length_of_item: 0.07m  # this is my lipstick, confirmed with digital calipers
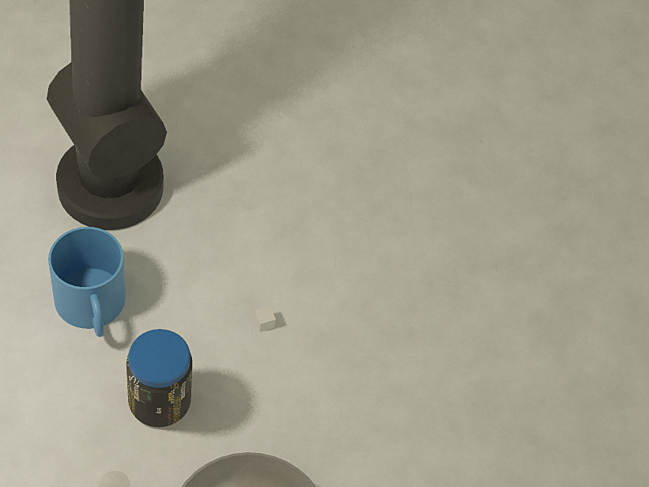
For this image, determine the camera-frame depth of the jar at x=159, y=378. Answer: approximately 1.4m
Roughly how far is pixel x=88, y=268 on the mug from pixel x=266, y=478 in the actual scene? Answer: approximately 0.37m
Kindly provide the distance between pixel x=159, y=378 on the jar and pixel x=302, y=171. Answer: approximately 0.44m
